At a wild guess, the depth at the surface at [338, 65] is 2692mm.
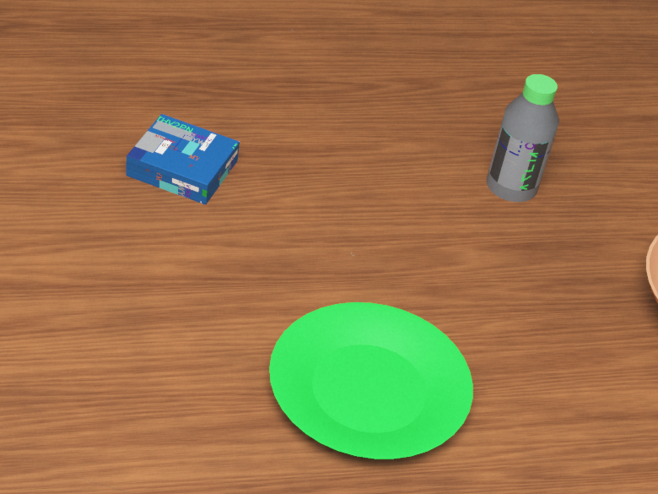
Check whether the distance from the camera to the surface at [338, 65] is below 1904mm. Yes
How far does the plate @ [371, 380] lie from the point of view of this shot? Approximately 1157mm
